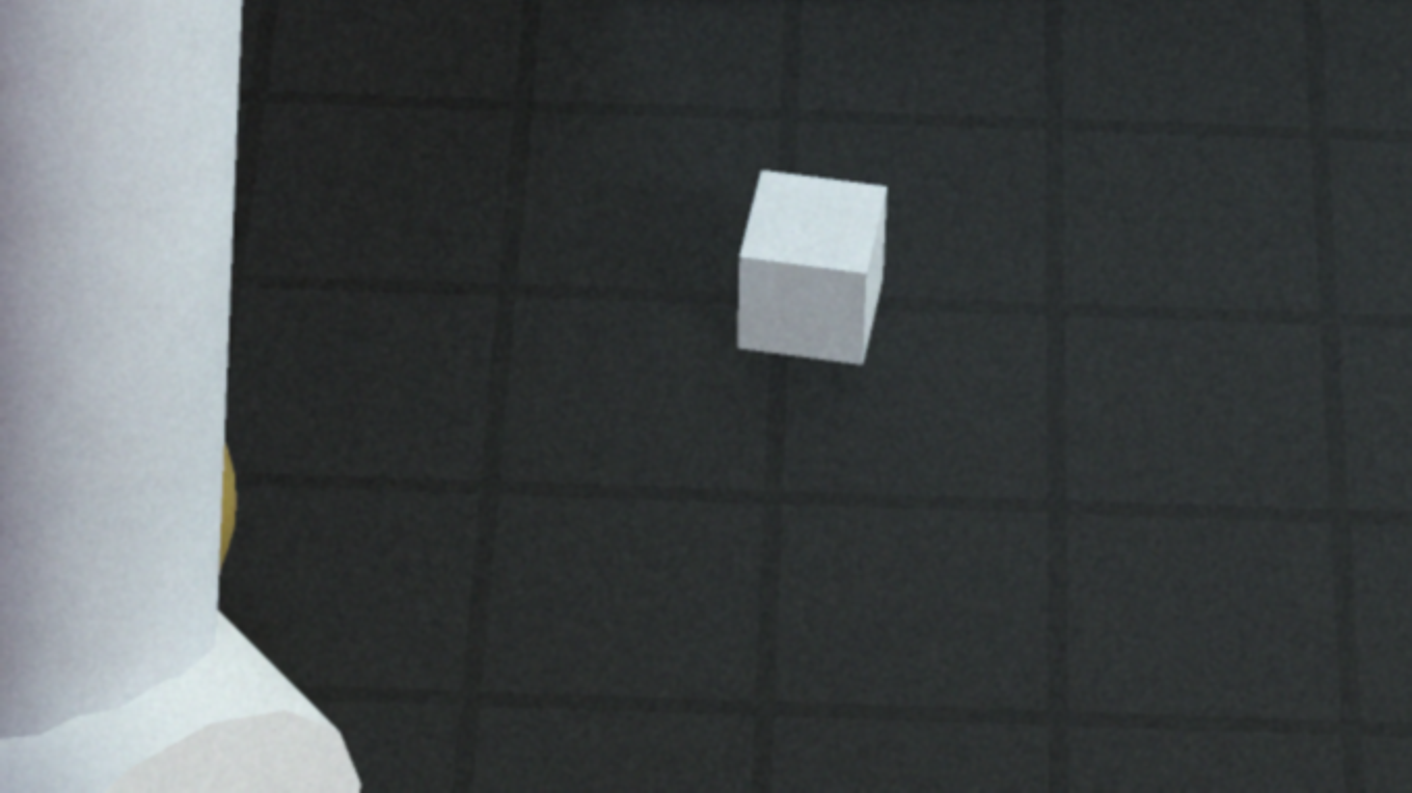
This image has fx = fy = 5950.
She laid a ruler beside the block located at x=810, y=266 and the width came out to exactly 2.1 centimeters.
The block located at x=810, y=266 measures 2.1 centimeters across.
